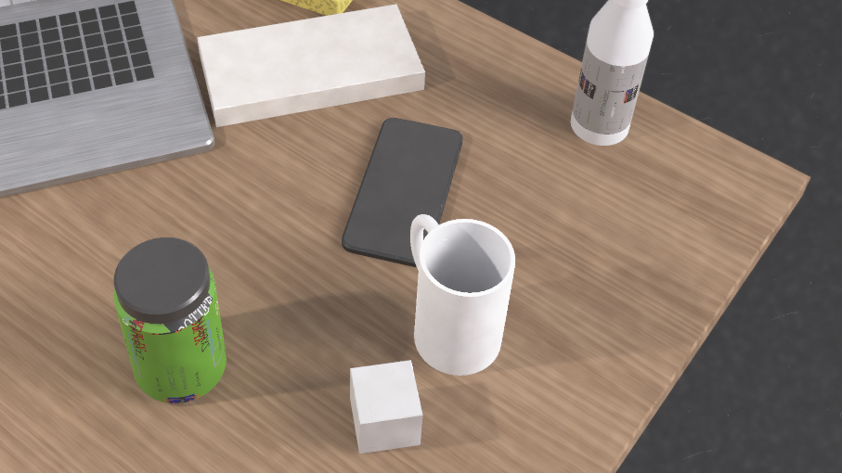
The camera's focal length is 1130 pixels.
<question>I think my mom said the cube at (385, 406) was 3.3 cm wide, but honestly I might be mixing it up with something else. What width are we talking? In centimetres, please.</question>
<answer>Looks like 4.6 cm.</answer>
